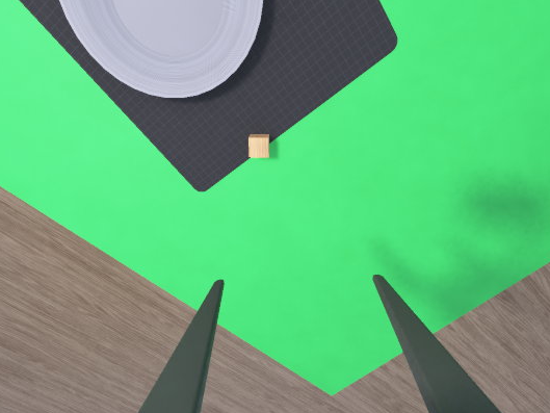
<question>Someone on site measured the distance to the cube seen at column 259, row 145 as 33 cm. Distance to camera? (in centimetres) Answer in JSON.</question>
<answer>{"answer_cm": 33}</answer>
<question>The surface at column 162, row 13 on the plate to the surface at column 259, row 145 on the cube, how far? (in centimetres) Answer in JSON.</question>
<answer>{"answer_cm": 17.3}</answer>
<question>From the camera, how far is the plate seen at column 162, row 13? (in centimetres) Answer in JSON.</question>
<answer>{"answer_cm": 29}</answer>
